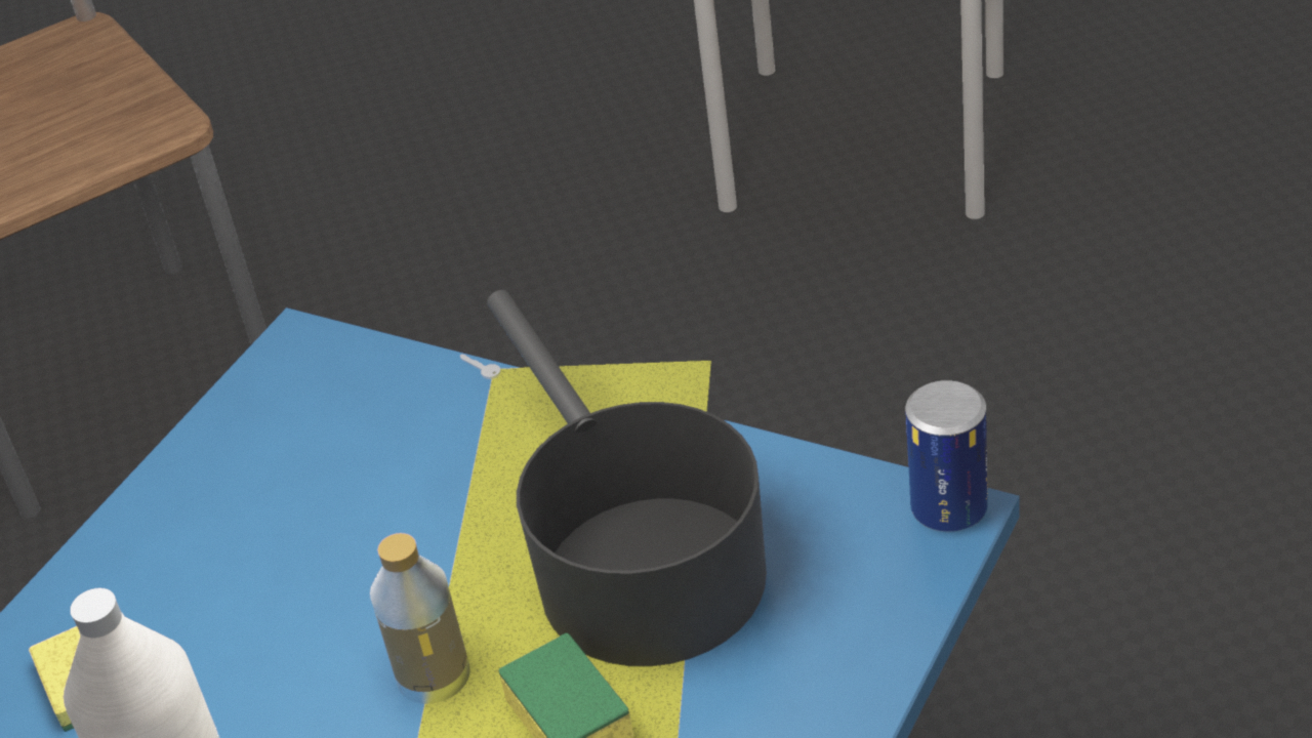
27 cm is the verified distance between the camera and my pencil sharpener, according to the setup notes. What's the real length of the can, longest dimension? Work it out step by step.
Depth ≈ 172.8 cm
Edges: (944, 380), (949, 531)
Size in the image = √((949 - 944)² + (531 - 380)²) = 151 px
Focal length ≈ 2050 px
Actual size = depth · size in the image / focal length = 172.8 · 151 / 2050 = 12.7 cm
